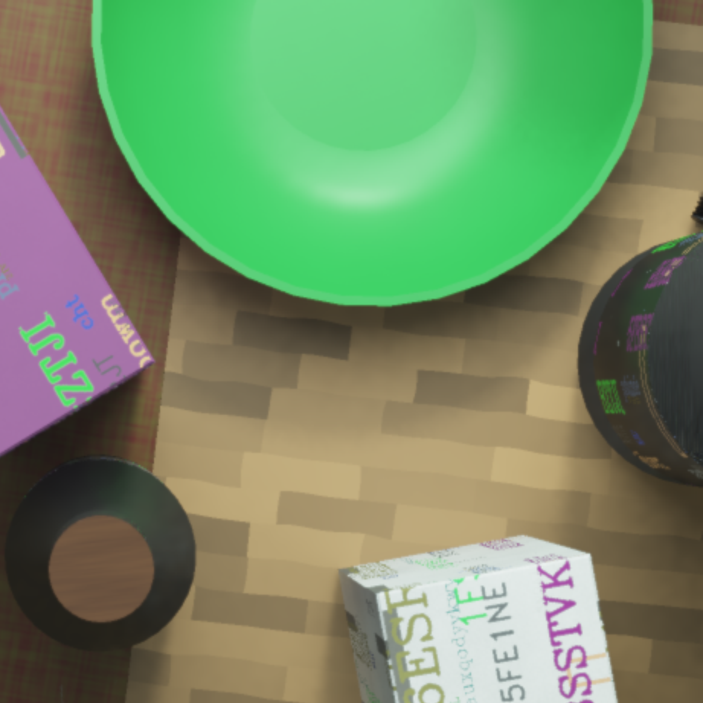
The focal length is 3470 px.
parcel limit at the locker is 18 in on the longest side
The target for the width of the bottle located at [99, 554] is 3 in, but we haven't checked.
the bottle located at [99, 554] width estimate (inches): 2
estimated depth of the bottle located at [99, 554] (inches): 39
